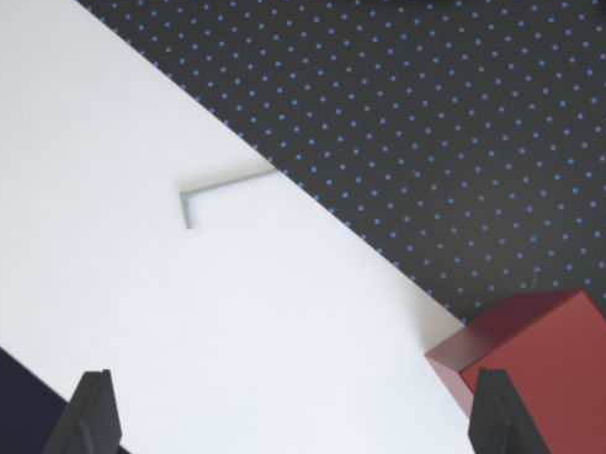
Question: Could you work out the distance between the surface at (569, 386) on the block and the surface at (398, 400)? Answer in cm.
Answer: 11.2

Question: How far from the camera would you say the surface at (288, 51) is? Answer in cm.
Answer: 34.7

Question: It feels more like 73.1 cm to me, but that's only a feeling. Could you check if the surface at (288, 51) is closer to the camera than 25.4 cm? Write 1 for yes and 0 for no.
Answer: 0

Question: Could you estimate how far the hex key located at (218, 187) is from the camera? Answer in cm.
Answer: 33.3

